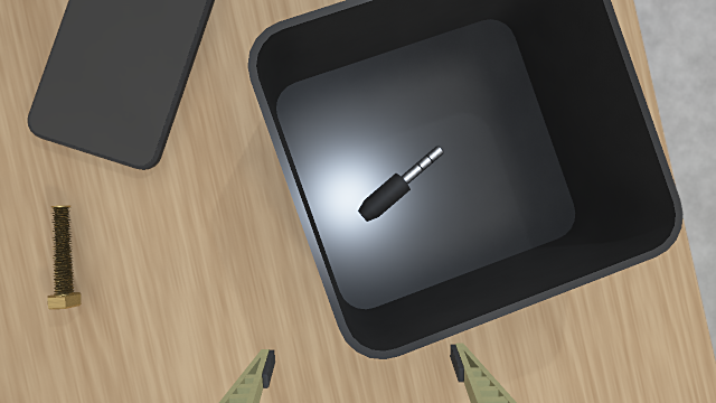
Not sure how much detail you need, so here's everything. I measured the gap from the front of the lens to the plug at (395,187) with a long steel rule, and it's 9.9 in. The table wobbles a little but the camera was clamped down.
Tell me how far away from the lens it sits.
9.9 in.
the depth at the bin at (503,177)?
Roughly 10.6 in.
